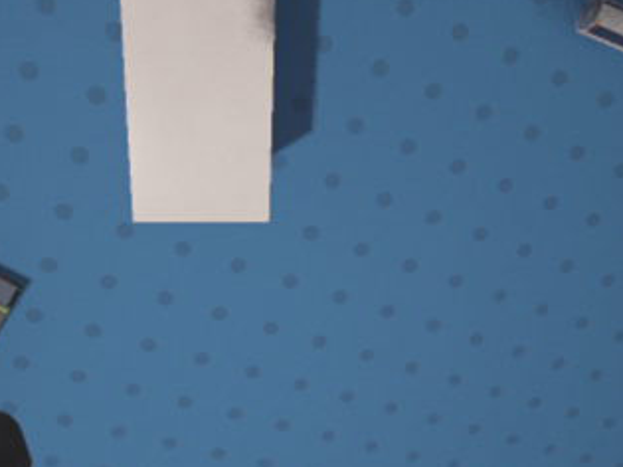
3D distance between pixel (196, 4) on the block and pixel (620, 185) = 10.4 inches
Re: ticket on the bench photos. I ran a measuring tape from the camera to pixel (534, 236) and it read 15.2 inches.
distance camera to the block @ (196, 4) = 9.4 inches
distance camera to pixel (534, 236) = 15.2 inches
